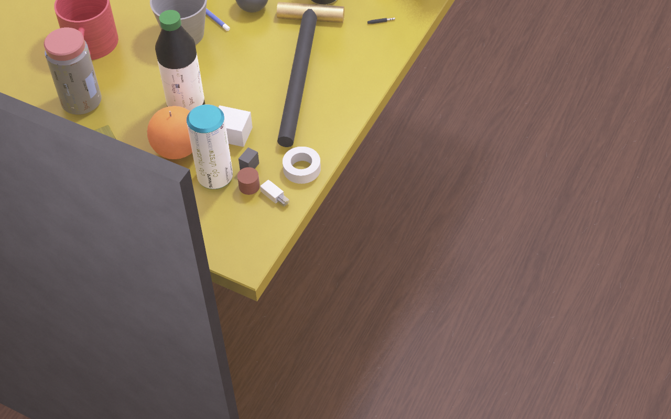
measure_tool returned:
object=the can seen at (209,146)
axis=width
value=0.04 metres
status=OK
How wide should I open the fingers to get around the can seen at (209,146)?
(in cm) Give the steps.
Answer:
Physical size ≈ 4.0 cm (from the question)
Answer: 4.0 cm
